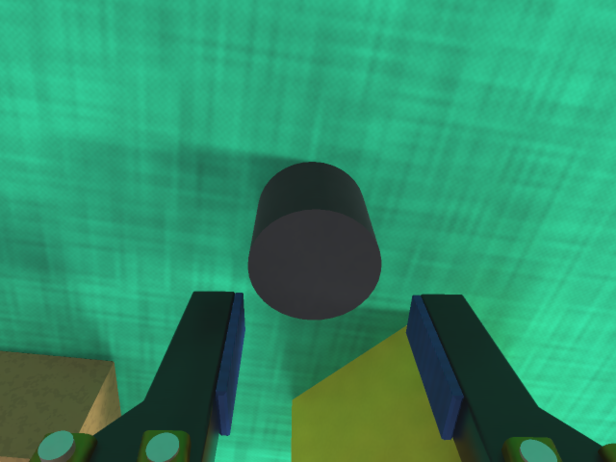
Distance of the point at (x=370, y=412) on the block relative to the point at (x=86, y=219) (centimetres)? 8.7 centimeters
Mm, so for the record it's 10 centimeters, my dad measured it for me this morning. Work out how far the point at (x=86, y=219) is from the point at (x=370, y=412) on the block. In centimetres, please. 10 centimeters
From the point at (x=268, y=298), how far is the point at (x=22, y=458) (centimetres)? 8.4 centimeters
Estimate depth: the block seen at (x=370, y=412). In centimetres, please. 12.9 centimeters
